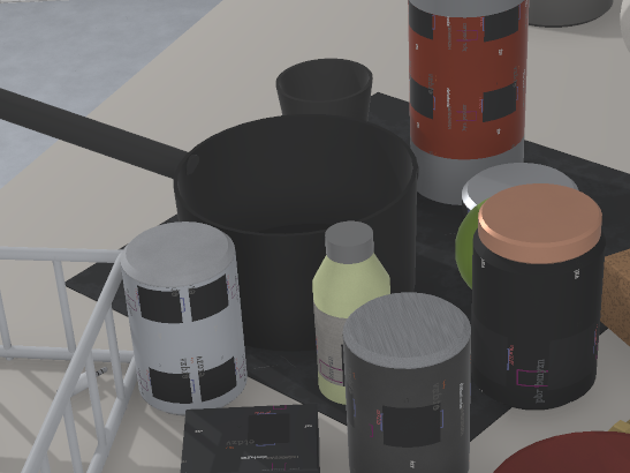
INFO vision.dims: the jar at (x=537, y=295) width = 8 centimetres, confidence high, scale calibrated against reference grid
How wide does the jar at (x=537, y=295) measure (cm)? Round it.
8

